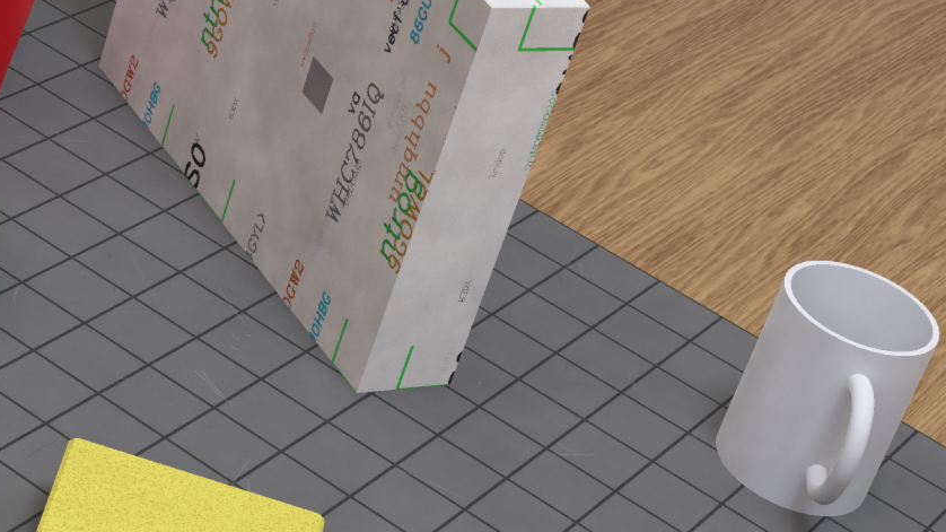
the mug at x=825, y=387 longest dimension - 0.12 m
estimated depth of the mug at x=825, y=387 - 1.32 m
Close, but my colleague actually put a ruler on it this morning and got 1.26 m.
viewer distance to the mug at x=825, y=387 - 1.26 m
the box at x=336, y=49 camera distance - 1.28 m
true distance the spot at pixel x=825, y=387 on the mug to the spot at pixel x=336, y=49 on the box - 0.26 m
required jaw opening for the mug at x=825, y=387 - 0.07 m
